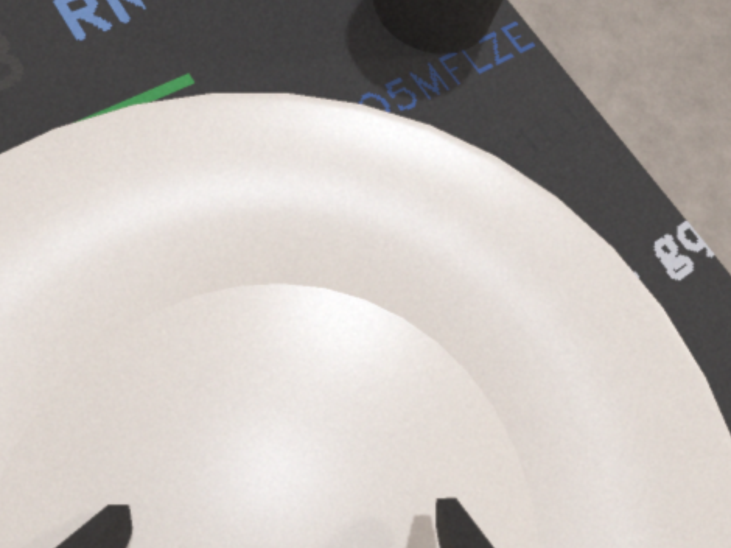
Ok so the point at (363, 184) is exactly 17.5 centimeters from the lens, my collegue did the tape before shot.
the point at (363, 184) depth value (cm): 17.5
